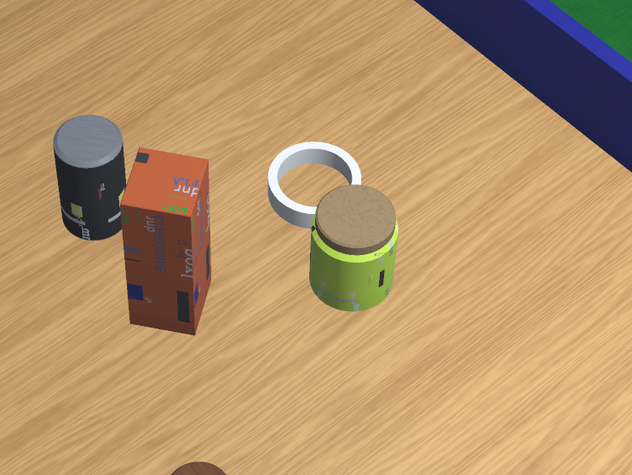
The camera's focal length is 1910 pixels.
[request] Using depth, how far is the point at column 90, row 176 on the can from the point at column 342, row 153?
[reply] 0.28 m
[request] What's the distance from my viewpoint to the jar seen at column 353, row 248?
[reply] 1.78 m
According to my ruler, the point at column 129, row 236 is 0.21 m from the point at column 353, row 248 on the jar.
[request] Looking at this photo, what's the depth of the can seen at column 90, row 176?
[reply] 1.83 m
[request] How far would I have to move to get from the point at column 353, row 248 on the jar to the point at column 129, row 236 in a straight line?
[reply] 0.21 m
